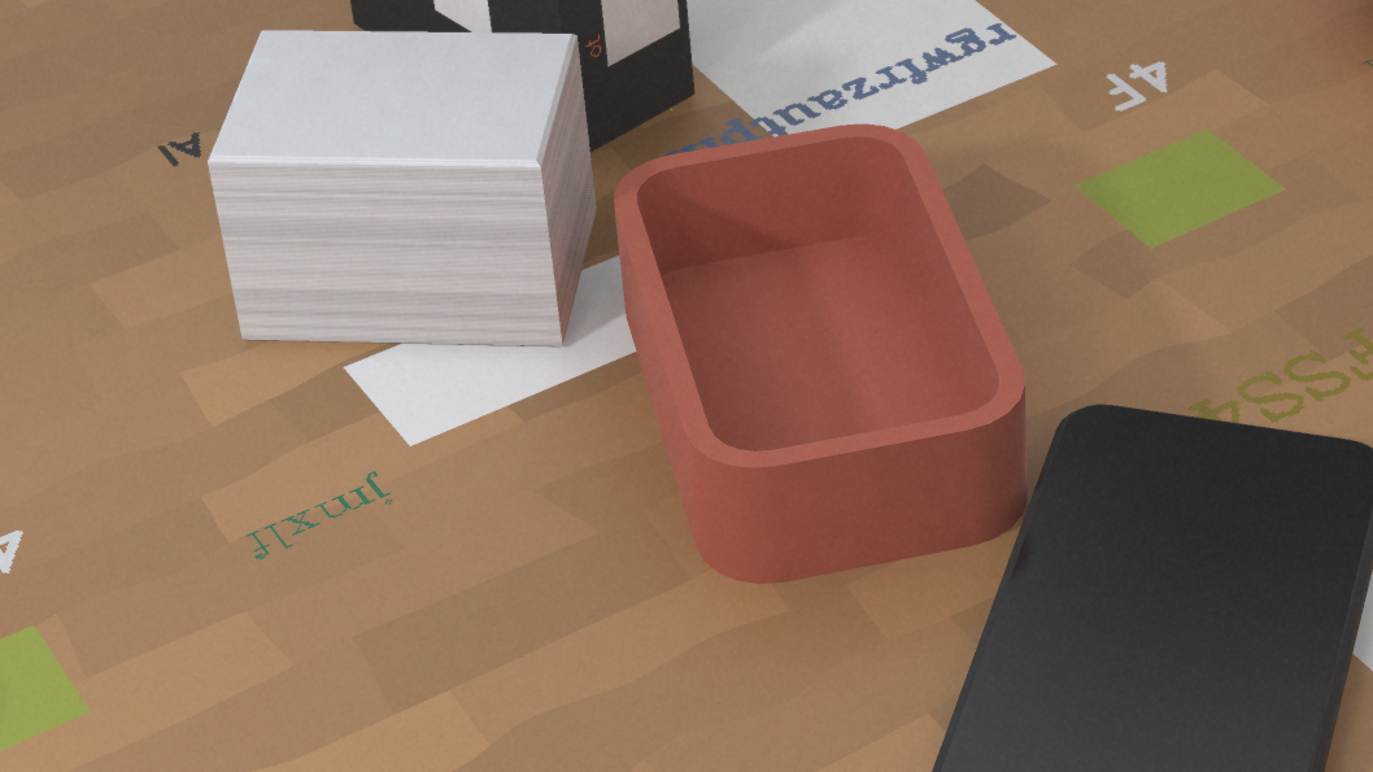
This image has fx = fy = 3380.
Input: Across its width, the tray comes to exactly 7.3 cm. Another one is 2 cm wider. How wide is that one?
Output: Going by the figure you gave, it's 9.3 cm.
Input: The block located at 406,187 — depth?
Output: 70.5 cm.
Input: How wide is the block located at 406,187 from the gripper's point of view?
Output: 8.6 cm
